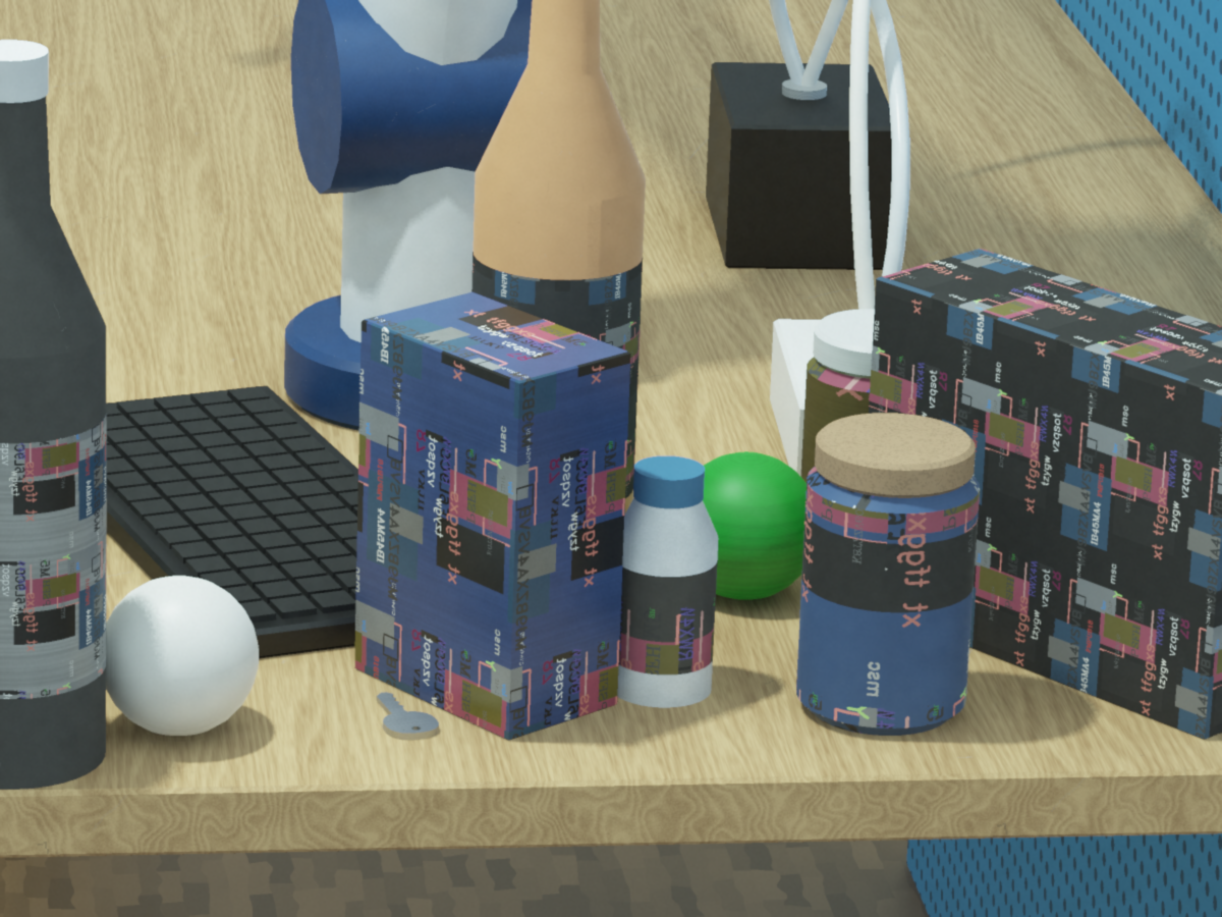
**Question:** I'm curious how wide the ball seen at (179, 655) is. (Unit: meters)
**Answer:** around 0.06 m

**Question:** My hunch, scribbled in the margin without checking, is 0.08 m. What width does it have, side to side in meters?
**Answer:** around 0.06 m

